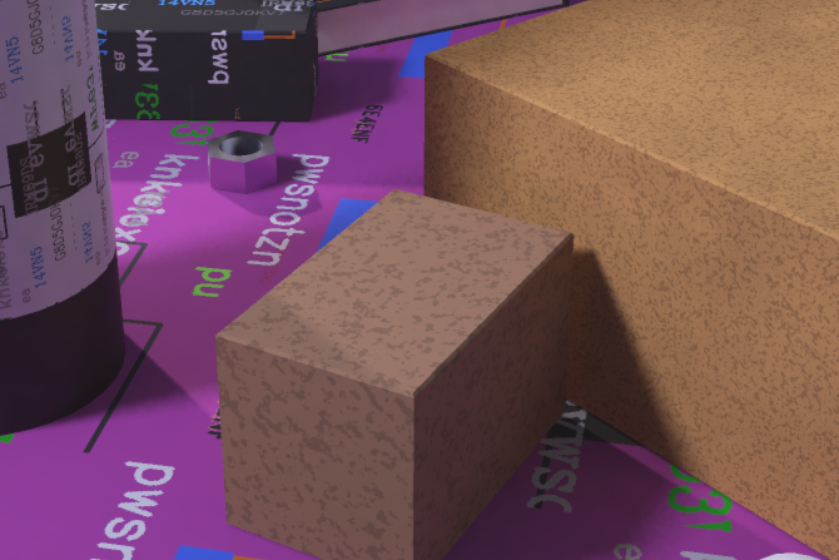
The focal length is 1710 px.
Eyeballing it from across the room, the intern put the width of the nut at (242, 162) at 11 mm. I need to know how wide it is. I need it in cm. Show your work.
Depth ≈ 65.4 cm
Endpoints: (208, 162), (276, 162)
Size in the image = 276 − 208 = 68 px
True size = depth × size in the image ÷ focal length = 65.4 × 68 ÷ 1710 = 2.6 cm
